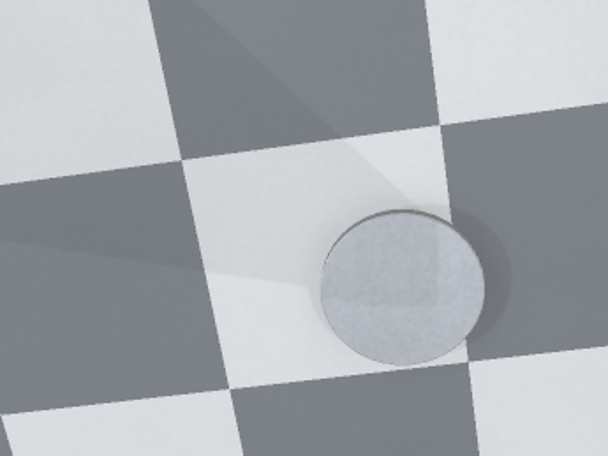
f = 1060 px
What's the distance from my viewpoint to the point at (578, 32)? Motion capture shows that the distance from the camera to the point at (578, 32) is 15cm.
15cm.
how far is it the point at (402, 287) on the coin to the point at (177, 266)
Approximately 3.5cm.
